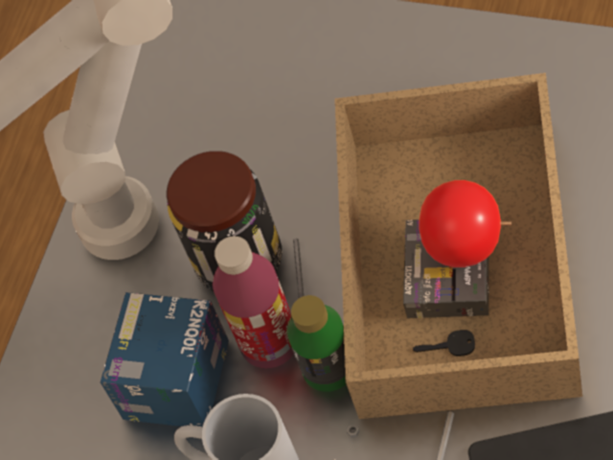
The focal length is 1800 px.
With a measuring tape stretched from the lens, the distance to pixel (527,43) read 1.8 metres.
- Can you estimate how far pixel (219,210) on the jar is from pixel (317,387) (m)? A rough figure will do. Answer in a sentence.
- Measured point to point, pixel (219,210) on the jar and pixel (317,387) are 0.2 metres apart.
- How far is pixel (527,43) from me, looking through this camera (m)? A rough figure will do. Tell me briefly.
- Pixel (527,43) is at a depth of 1.8 metres.
